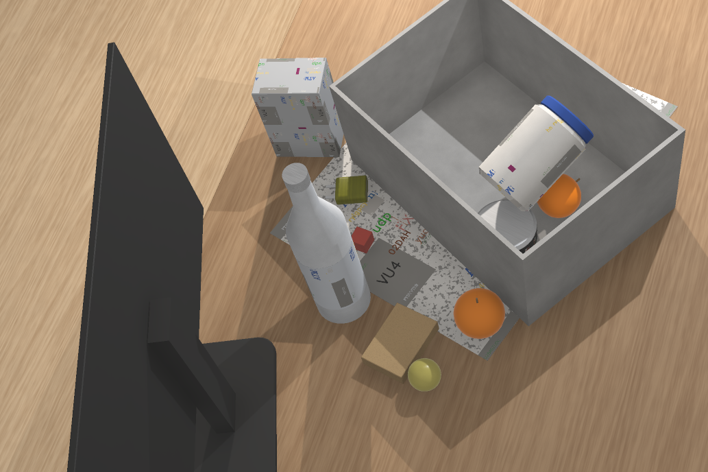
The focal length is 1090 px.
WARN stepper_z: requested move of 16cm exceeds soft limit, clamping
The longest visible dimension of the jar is 13cm.
